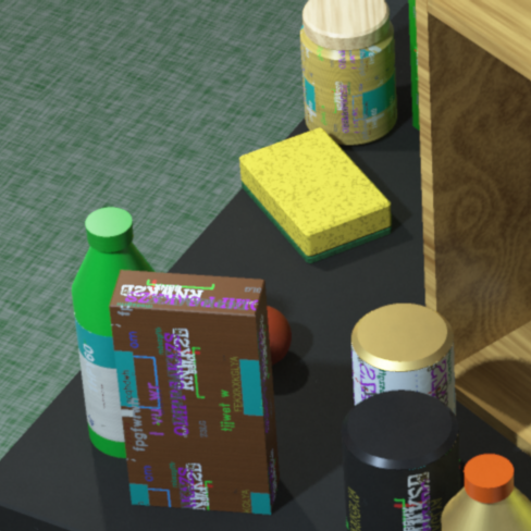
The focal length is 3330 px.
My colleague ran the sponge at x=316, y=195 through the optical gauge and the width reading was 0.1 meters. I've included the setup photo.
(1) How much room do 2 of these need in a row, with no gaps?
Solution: 0.2 meters
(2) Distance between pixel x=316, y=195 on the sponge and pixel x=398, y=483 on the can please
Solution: 0.51 meters
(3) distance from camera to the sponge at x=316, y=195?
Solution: 3.19 meters
